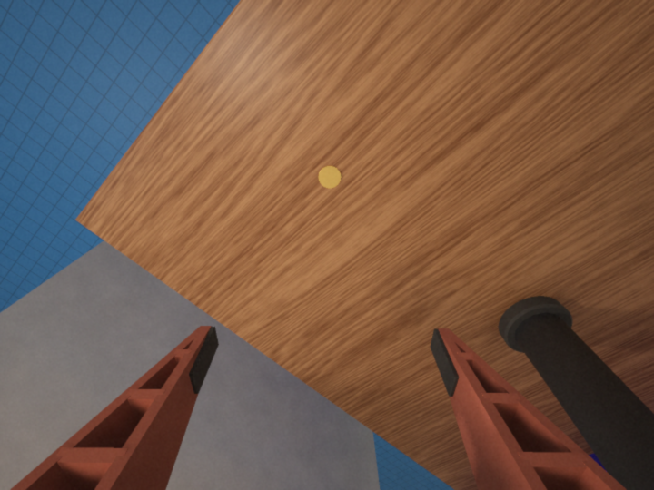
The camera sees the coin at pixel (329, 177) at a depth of 34.6 centimetres.
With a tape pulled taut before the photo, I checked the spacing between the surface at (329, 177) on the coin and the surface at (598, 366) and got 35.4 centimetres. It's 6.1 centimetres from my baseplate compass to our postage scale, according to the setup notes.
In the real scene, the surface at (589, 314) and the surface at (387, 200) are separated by 34.5 centimetres, point to point.
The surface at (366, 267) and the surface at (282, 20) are 27.9 centimetres apart.
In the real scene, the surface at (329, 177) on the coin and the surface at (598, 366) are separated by 35.4 centimetres, point to point.
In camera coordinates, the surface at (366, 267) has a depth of 40.3 centimetres.
